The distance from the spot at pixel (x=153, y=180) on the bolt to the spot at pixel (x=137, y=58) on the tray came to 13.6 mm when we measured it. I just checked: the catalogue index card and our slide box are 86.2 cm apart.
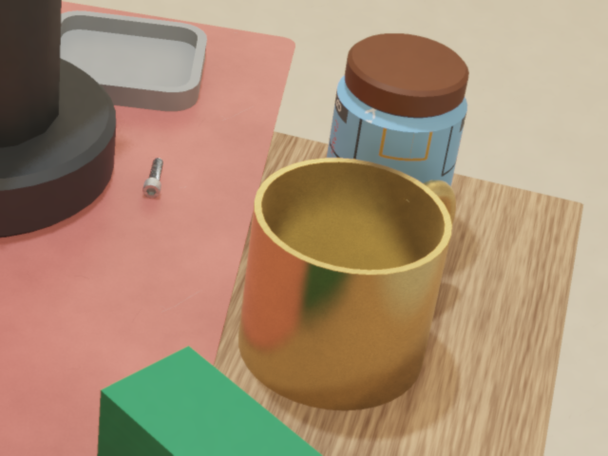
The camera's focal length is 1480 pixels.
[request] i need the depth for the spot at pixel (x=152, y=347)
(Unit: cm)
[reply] 67.1 cm
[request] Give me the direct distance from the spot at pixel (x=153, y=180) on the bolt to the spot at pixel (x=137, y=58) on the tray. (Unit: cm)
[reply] 13.6 mm can't be right. It looks like about 13.6 cm.
